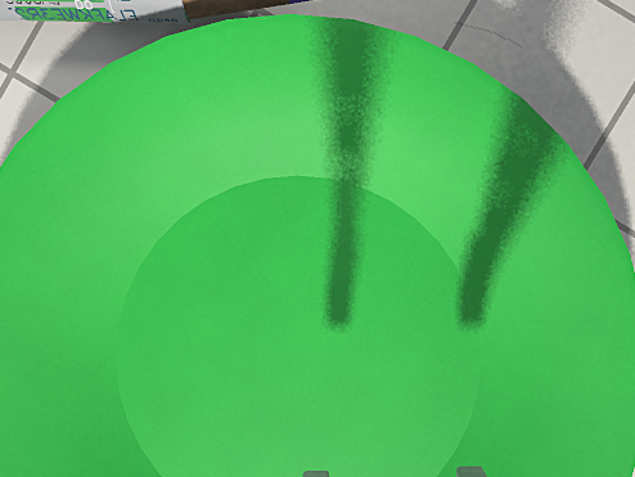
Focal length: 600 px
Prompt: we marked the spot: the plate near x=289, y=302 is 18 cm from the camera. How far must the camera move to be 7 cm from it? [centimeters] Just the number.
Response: 11

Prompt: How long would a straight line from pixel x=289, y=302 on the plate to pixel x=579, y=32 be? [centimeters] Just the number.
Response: 11.9

